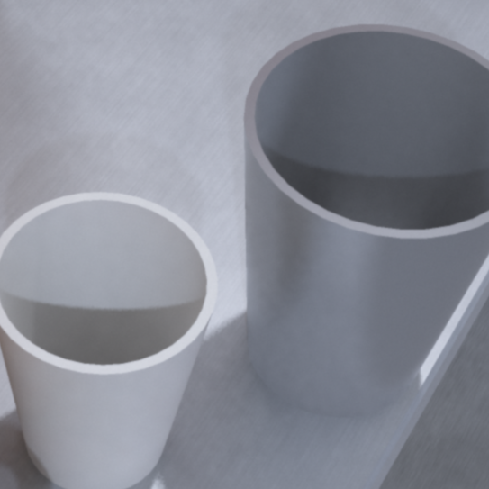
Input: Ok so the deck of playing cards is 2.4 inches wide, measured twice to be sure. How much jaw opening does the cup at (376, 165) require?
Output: About 3 inches.
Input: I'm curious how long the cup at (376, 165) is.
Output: around 5 inches
